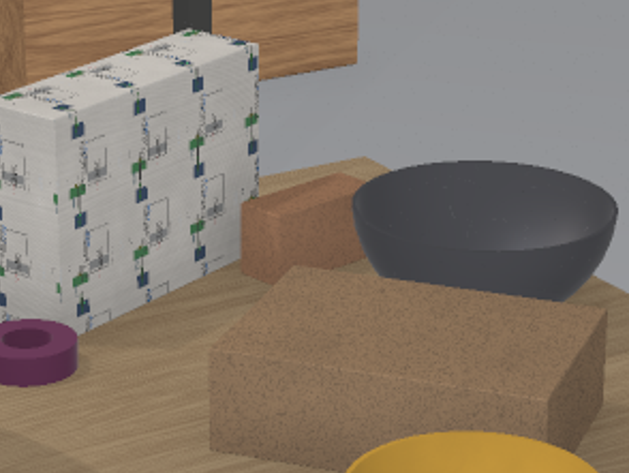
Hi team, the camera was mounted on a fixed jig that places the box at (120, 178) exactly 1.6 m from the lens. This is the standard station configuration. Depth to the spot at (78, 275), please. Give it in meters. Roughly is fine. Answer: 1.6 m
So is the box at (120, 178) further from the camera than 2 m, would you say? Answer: no
